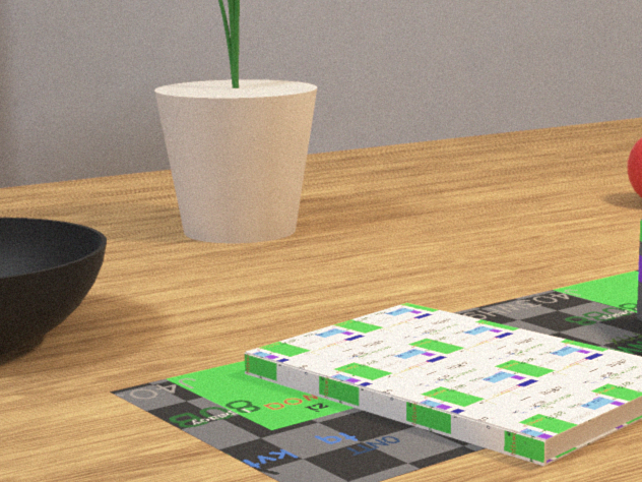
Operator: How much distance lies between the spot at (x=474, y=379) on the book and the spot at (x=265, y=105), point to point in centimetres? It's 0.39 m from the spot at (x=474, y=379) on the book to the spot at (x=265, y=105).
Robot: 39 centimeters
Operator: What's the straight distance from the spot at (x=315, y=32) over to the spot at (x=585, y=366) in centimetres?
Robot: 255 centimeters
